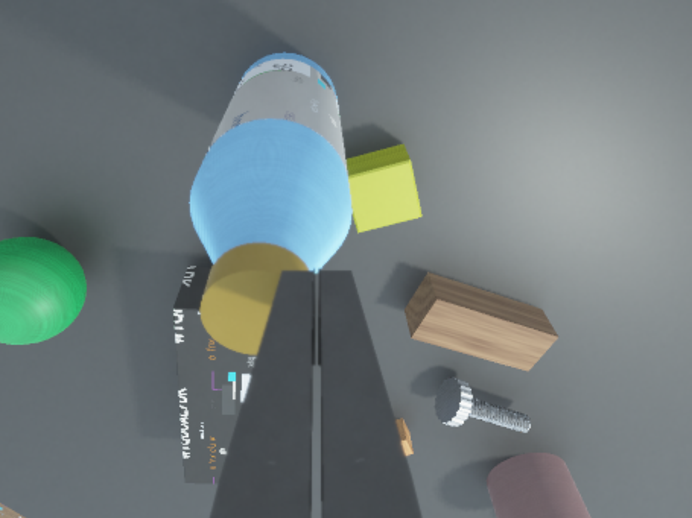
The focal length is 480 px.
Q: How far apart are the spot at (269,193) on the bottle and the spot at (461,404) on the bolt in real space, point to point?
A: 30.4 centimeters
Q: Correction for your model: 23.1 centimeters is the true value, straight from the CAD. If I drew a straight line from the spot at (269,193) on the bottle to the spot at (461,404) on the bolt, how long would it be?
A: 23.1 centimeters
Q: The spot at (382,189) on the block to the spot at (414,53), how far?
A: 5.8 centimeters
